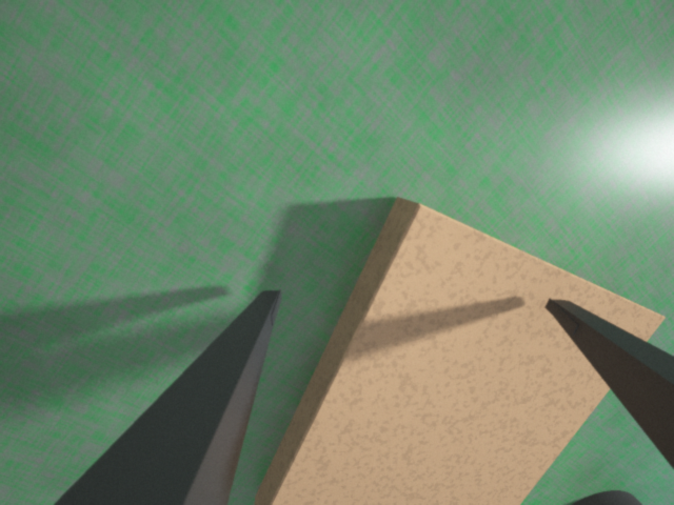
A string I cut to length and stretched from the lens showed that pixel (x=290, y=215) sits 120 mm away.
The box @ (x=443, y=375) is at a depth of 127 mm.
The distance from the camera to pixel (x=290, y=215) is 120 mm.
